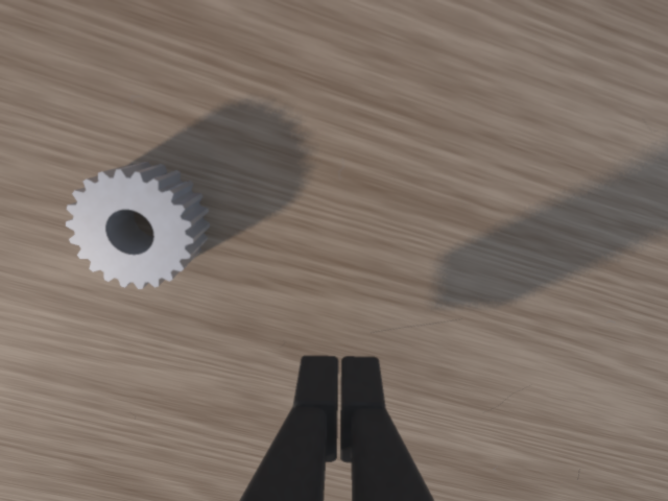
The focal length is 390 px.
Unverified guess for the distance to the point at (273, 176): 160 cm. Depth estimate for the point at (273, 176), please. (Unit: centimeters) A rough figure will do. 10 cm or so.
